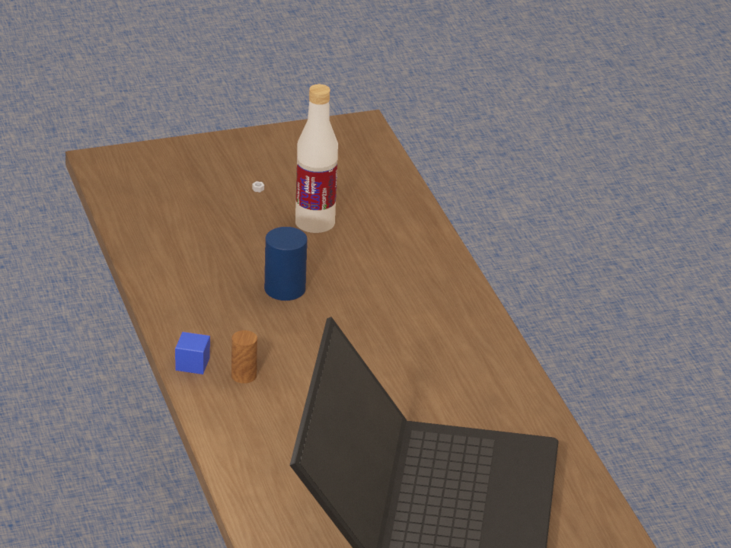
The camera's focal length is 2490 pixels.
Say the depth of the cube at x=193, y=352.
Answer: approx. 341cm
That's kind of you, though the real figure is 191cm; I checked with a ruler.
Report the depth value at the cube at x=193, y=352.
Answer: 191cm
